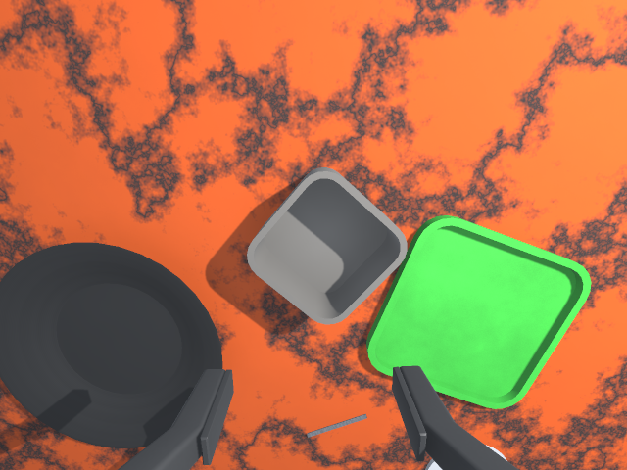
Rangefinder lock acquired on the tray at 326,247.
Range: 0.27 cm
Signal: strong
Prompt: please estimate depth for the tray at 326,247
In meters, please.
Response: About 0.27 meters, going by the photo. Is 0.27 cm a typo?

